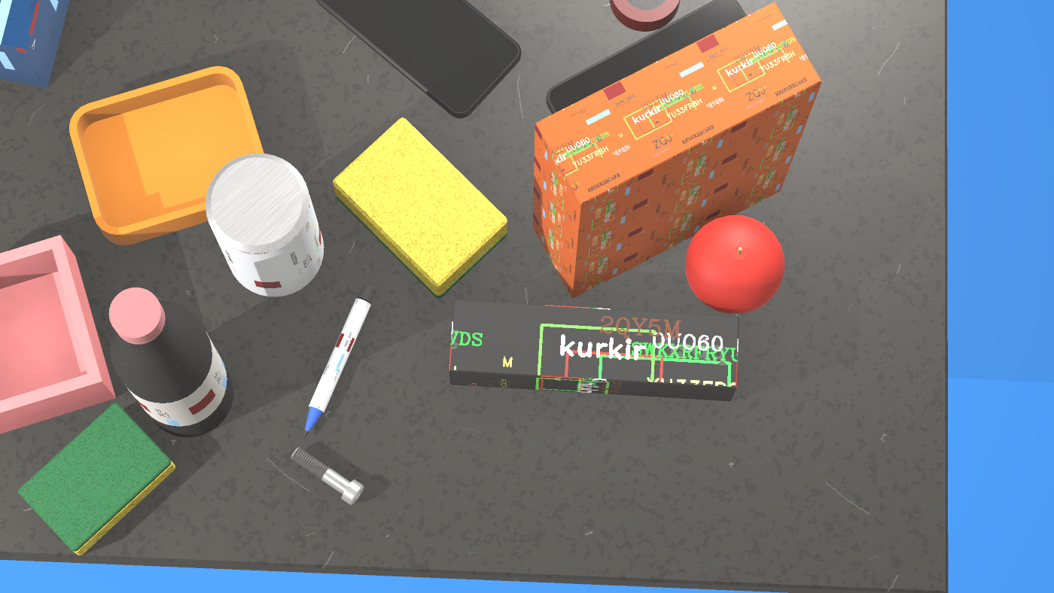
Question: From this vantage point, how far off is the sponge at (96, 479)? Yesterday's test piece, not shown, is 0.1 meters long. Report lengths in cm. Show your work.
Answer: Physical span: about 8.5 cm
Edges: (48, 524), (145, 434)
Span in the image = sqrt((145 - 48)^2 + (524 - 434)^2) = 132 px
Focal length: about 2350 px
Depth = focal length * physical span / span in the image = 2350 * 8.5 / 132 = 151.3 cm
